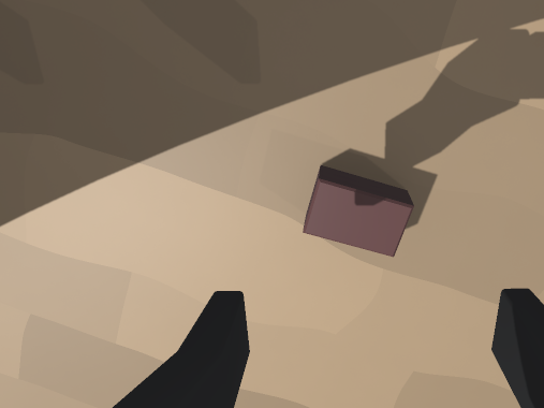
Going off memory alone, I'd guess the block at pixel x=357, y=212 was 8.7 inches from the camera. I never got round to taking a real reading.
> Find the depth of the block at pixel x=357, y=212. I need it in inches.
7.2 inches.
